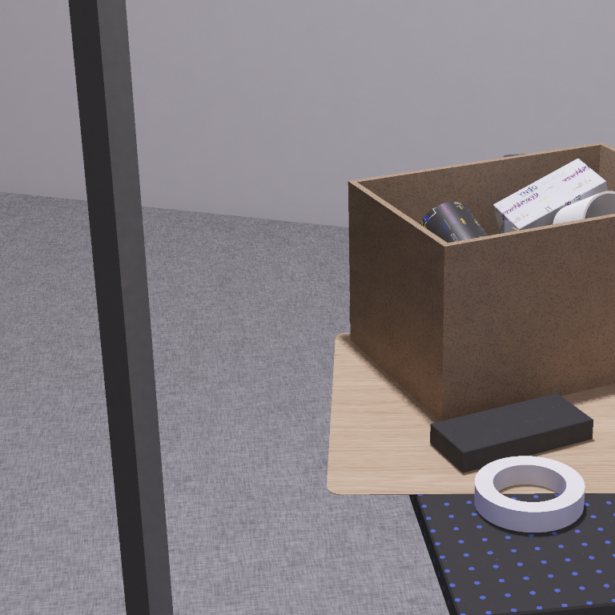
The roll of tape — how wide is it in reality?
0.11 m.
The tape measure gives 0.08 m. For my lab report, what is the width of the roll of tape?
0.08 m.
